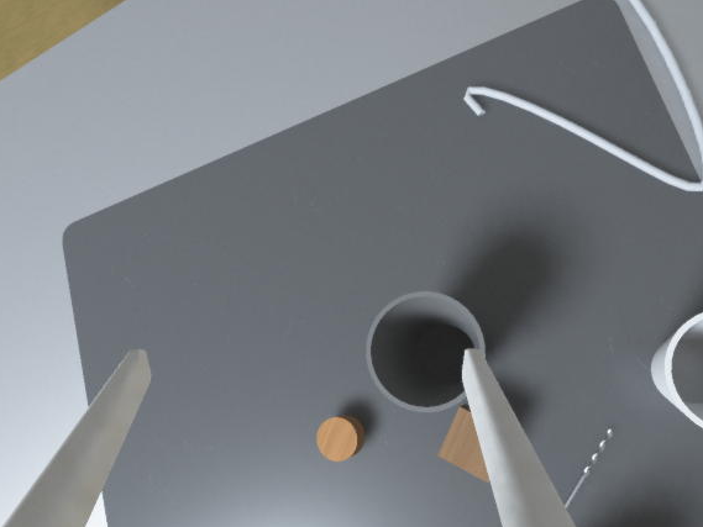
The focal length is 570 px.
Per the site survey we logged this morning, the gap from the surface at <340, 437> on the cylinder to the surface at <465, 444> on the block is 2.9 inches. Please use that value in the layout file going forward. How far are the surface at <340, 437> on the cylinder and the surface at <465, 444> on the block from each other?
2.9 inches, going by the figure you gave.
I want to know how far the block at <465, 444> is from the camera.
11.5 inches.
